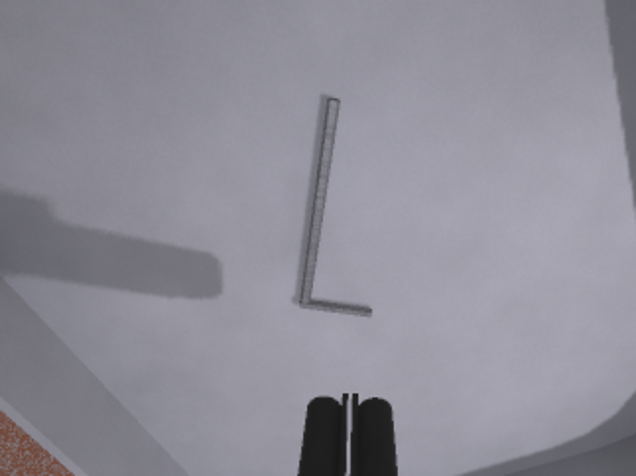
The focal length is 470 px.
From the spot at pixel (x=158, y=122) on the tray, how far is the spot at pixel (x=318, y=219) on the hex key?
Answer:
57 mm.
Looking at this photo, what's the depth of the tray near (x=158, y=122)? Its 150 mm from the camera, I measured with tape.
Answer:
150 mm.
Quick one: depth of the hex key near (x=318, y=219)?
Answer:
156 mm.
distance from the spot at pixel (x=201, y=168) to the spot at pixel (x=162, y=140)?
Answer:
14 mm.
